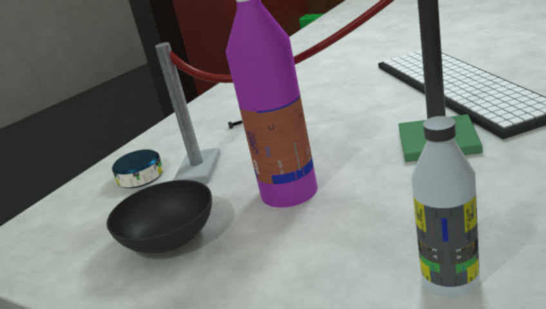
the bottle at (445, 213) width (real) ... 0.06 meters.
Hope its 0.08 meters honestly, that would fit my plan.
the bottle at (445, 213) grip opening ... 0.06 meters.
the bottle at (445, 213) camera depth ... 0.56 meters.
